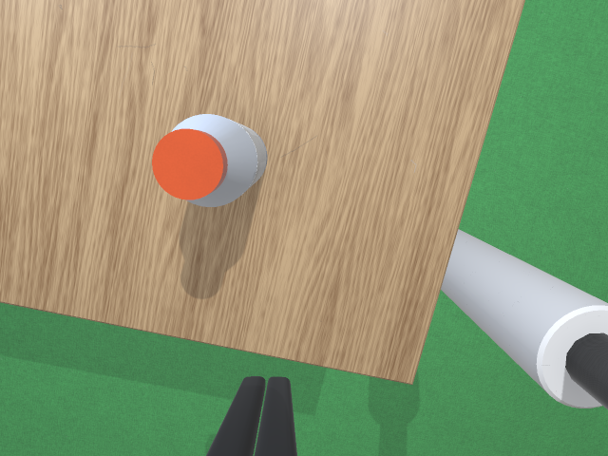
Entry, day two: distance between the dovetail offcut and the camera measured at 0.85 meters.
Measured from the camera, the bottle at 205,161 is 0.185 meters away.
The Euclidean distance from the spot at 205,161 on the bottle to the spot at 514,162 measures 1.052 meters.
